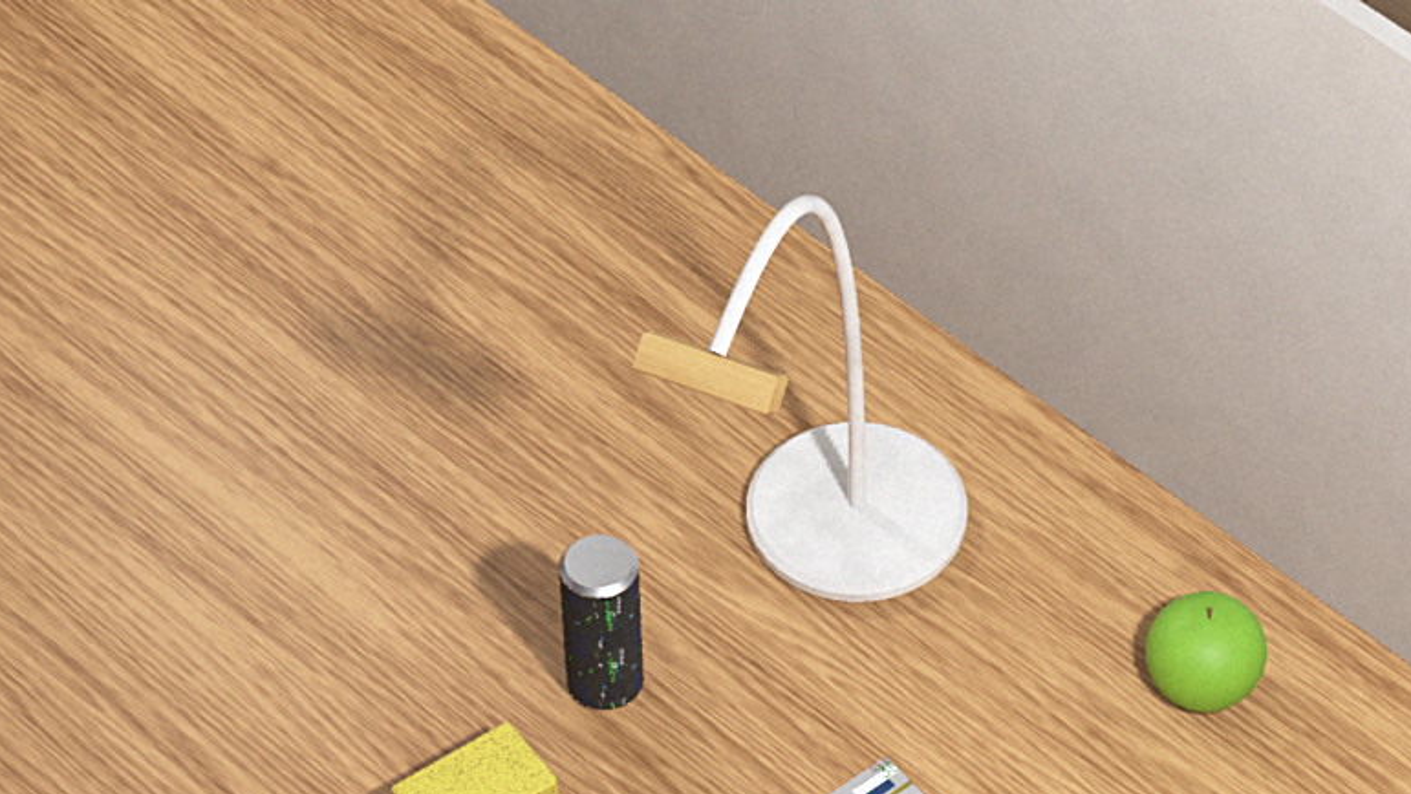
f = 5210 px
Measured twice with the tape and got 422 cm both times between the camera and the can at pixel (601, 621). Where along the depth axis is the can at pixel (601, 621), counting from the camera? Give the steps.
Distance from the camera = 422.0 cm (given)
Answer: 422.0 cm
